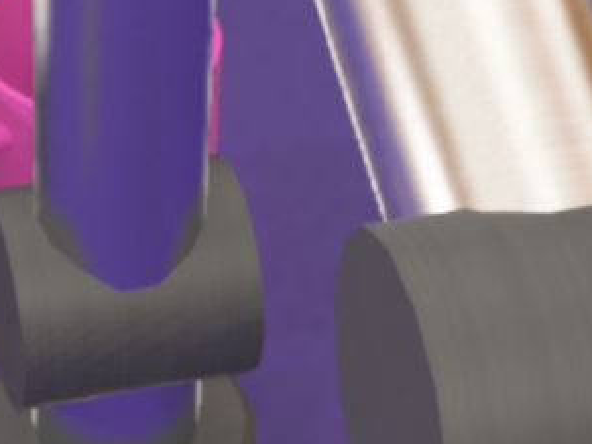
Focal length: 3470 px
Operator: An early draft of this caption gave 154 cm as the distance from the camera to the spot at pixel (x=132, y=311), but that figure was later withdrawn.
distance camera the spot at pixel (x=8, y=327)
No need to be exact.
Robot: 114 cm.
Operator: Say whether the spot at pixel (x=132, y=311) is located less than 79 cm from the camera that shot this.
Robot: No
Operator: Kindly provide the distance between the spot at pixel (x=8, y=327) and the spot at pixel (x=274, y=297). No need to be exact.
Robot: 18 cm
